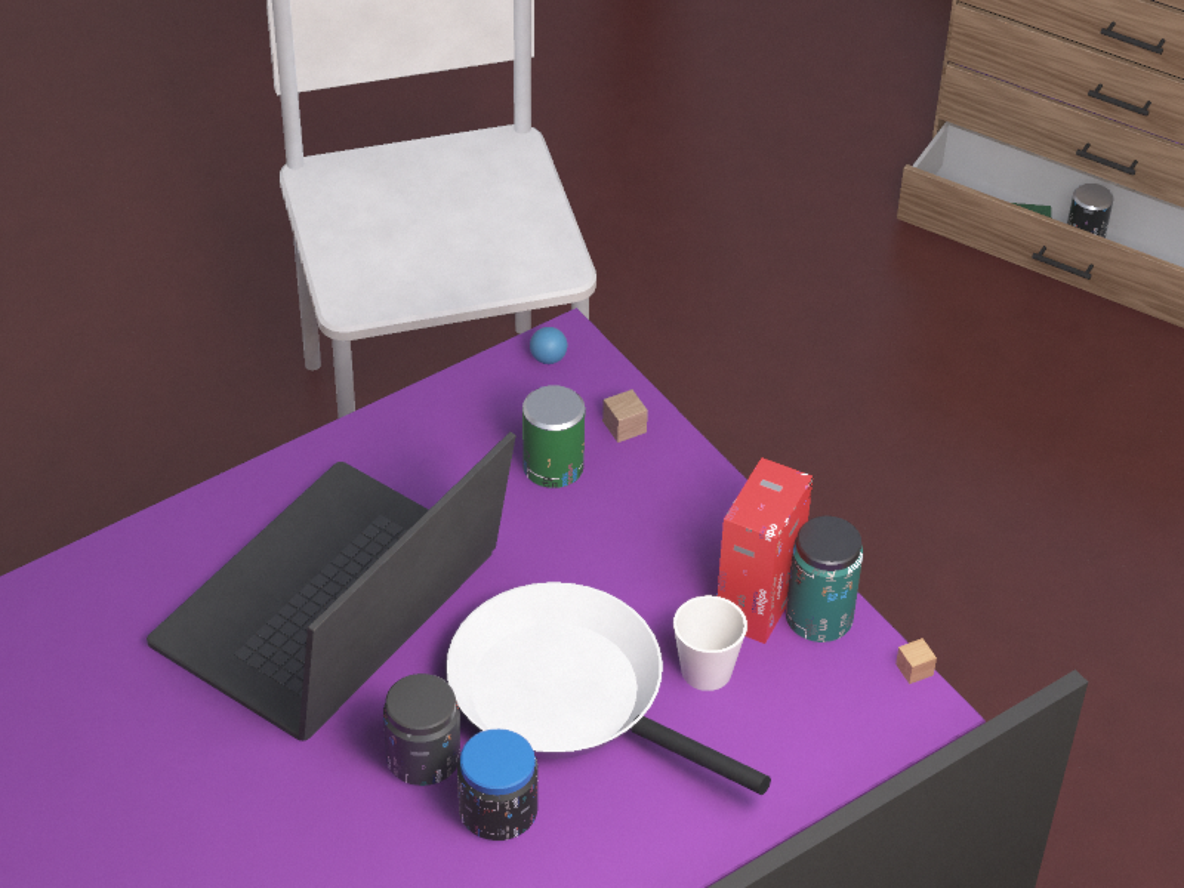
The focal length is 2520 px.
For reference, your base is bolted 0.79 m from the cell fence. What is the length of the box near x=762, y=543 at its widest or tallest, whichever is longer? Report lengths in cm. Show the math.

Distance from the camera ≈ 284.0 cm
Edges: (743, 610), (779, 465)
Size in pixels = √((779 − 743)² + (610 − 465)²) = 149 px
Physical size = distance from the camera × size in pixels ÷ focal length = 284.0 × 149 ÷ 2520 = 16.8 cm
